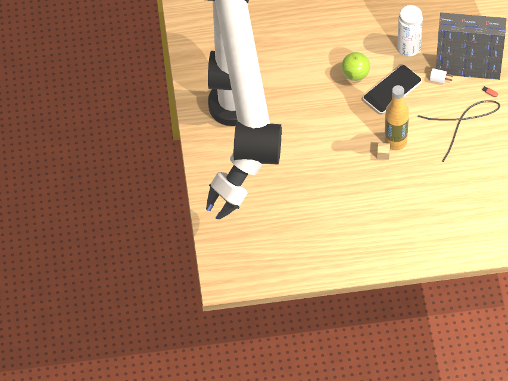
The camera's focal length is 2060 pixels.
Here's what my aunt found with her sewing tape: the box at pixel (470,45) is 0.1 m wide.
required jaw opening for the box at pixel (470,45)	0.1 m
